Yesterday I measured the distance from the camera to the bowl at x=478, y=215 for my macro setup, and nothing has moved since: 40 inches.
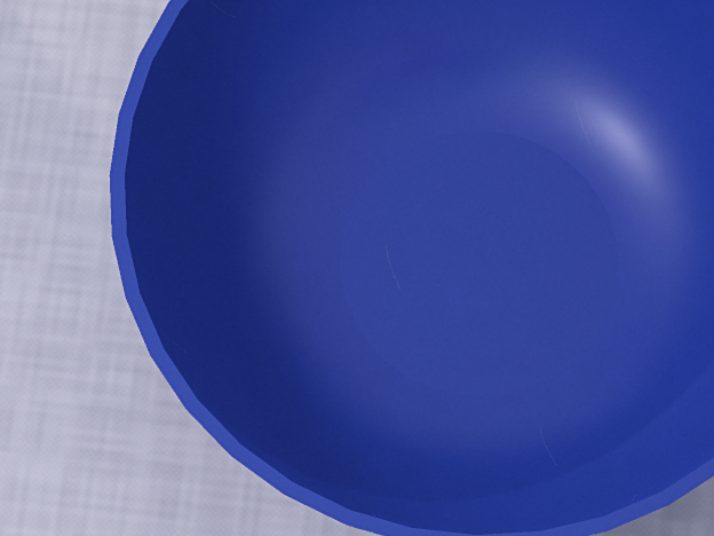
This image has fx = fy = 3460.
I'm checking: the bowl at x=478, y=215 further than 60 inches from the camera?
no
